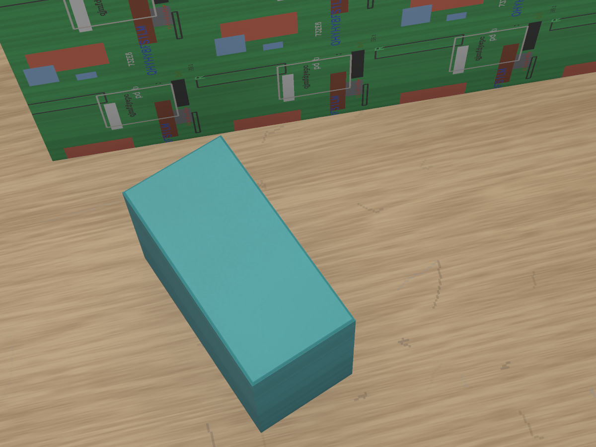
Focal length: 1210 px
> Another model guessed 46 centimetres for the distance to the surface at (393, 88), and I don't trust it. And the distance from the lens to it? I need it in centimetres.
43.4
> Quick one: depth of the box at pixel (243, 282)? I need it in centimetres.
36
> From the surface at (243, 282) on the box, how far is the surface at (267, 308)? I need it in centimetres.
1.1
